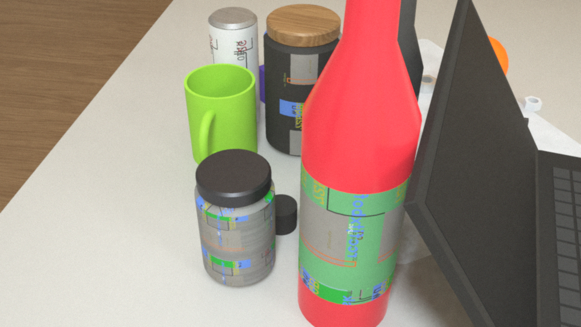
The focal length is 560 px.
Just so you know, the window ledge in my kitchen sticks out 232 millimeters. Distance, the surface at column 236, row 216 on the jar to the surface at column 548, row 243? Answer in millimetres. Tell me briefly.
roughly 289 millimeters
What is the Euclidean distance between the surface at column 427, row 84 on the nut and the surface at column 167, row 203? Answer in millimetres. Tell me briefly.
Approximately 371 millimeters.
